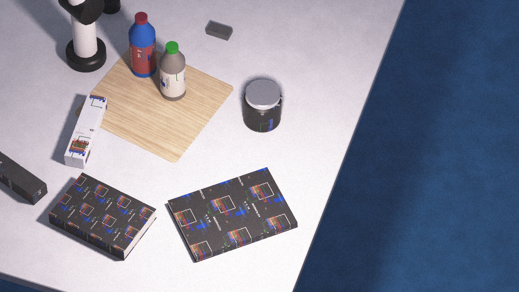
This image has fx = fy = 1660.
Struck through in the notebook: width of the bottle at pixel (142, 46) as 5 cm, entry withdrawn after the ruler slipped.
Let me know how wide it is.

Somewhere near 6 cm.

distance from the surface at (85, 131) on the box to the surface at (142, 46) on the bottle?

They're about 24 cm apart.

